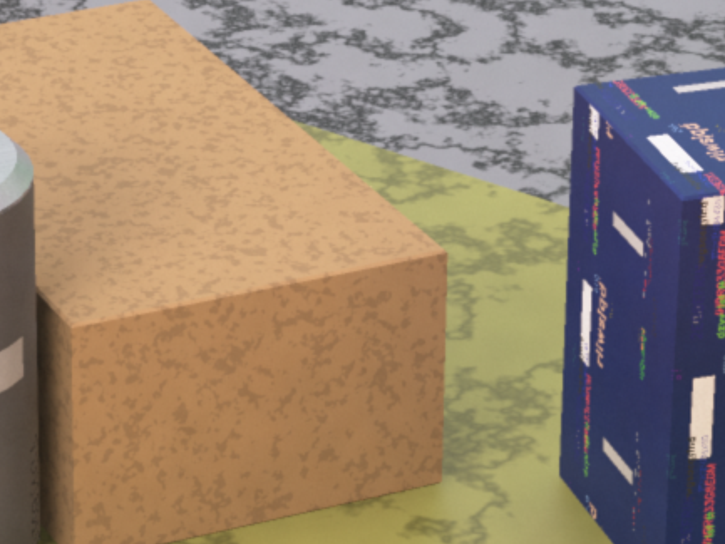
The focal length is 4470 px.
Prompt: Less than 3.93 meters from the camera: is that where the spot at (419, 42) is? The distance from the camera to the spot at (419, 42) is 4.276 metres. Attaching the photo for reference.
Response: no

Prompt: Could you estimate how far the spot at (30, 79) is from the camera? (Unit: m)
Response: The camera is 1.587 meters from the spot at (30, 79).

